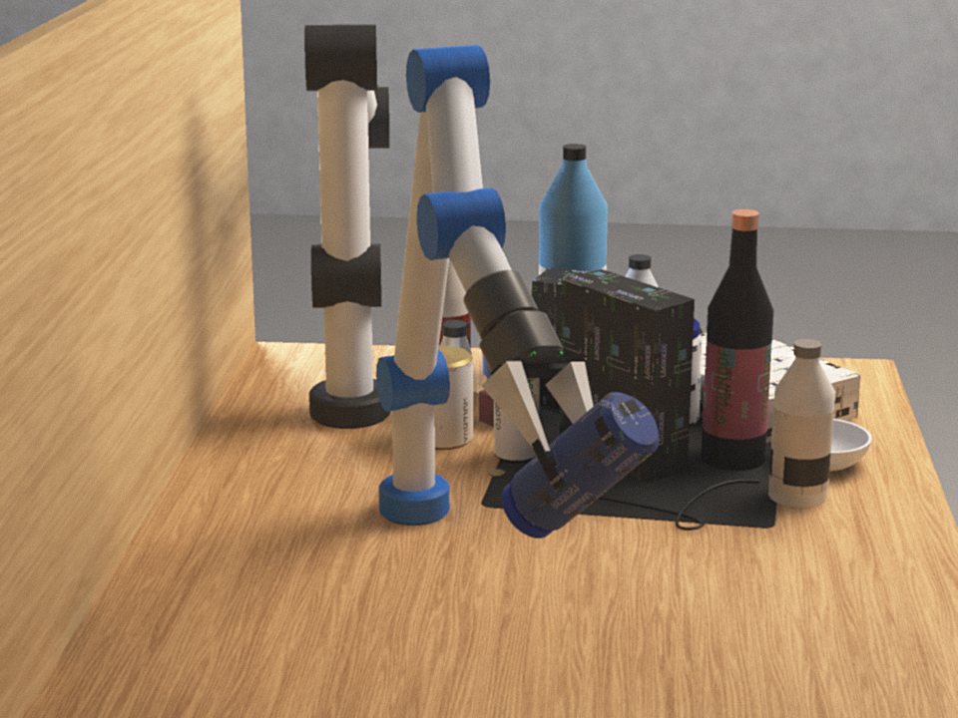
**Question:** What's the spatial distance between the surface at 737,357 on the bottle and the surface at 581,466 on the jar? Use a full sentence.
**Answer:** Between the surface at 737,357 on the bottle and the surface at 581,466 on the jar, the distance is 0.62 metres.

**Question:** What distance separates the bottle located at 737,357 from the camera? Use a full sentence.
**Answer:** The z-distance from the camera to the bottle located at 737,357 is 2.07 metres.

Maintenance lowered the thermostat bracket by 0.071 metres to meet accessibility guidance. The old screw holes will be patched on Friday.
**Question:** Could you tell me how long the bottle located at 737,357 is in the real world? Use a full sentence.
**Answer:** Along its longest axis, the bottle located at 737,357 measures 0.31 metres.

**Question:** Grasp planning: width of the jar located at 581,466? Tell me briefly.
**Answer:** Width-wise, the jar located at 581,466 comes in at 0.06 metres.

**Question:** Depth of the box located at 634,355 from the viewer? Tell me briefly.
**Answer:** The depth of the box located at 634,355 is 2.06 metres.

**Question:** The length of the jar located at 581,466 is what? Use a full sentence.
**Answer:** The true length of the jar located at 581,466, not its pixel size, is 0.16 metres.

